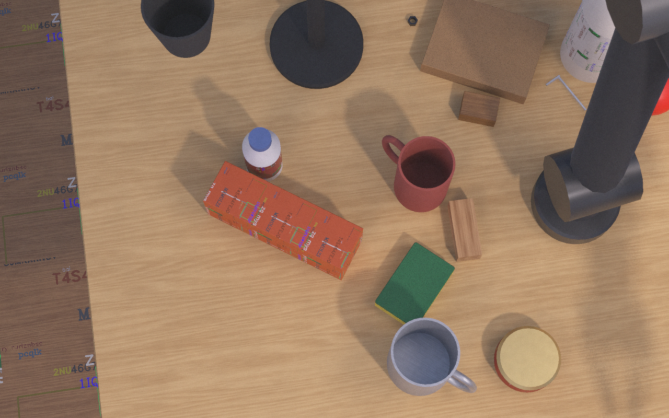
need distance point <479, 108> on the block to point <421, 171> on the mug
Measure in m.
I'd say 0.12 m.
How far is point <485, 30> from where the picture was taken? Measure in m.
The depth is 1.69 m.
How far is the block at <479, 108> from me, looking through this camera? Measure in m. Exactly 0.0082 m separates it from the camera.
0.0082 m can't be right. It looks like about 1.66 m.
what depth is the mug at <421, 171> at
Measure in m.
It's roughly 1.66 m from the lens.
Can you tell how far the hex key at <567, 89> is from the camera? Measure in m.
Around 1.69 m.
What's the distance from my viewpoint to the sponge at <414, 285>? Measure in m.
Close to 1.59 m.
